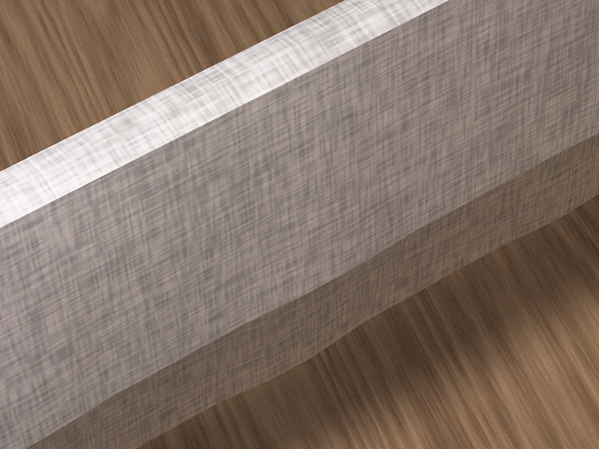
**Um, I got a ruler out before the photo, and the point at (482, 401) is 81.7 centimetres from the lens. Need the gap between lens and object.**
81.7 centimetres

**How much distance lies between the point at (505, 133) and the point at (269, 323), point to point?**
Approximately 10.9 centimetres

